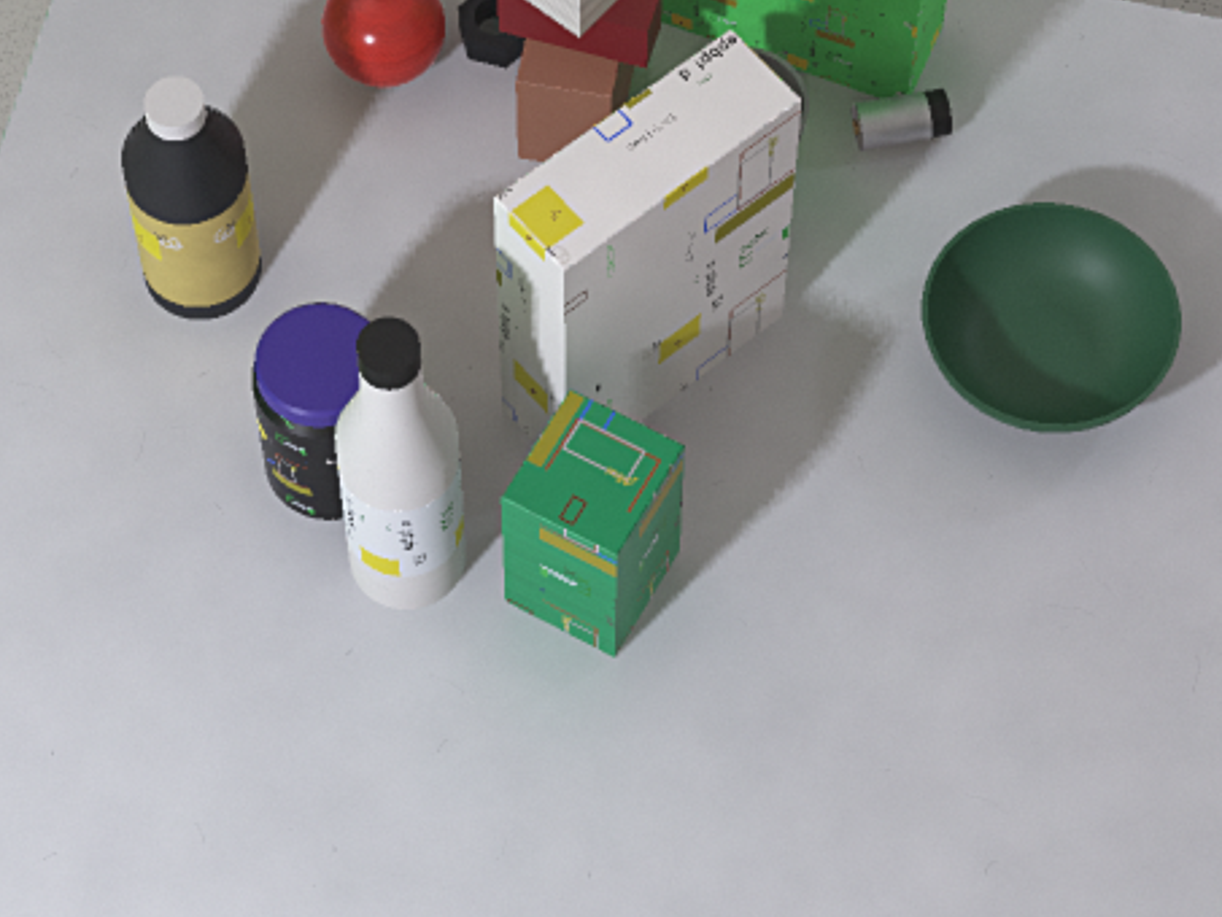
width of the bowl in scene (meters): 0.13
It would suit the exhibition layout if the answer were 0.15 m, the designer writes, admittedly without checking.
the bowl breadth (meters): 0.13
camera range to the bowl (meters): 2.09
